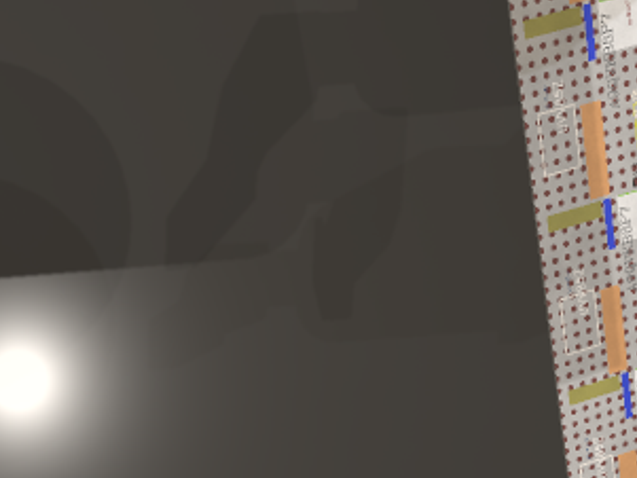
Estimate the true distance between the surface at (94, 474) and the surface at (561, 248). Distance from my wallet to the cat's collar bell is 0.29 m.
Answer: ~1.09 m
